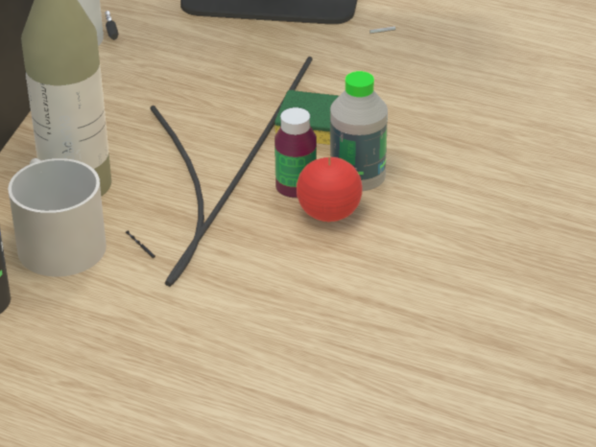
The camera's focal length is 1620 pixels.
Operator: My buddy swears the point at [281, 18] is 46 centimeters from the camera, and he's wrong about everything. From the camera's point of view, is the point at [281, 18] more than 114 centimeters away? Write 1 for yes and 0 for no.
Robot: 1
